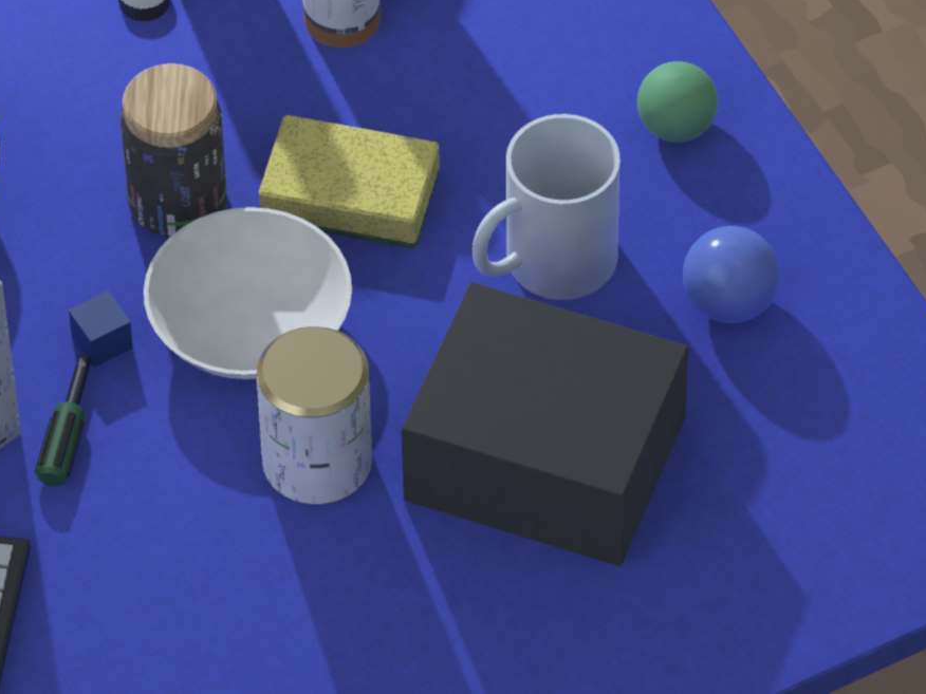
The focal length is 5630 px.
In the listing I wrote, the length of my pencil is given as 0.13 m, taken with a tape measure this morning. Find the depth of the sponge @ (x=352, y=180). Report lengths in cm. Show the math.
True size ~ 11.6 cm
Opposite edges: (268, 166), (431, 197)
Size in pixels = sqrt((431 - 268)**2 + (197 - 166)**2) = 166 px
Distance from the camera = focal length * true size / size in pixels = 5630 * 11.6 / 166 = 393.4 cm
